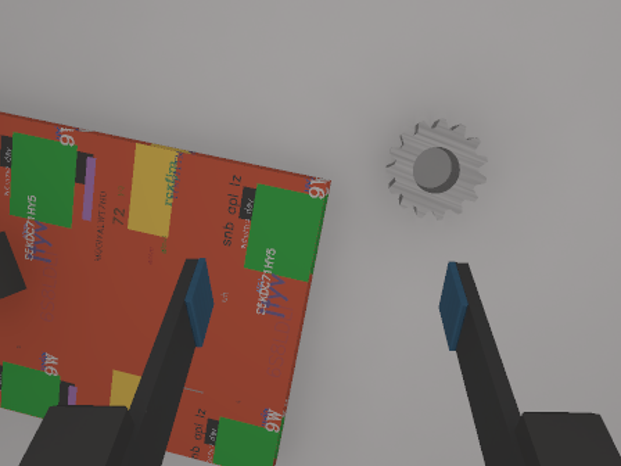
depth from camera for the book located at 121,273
19.7 cm
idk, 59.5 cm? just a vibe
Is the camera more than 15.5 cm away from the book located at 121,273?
yes
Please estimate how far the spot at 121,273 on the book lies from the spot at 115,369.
4.3 cm
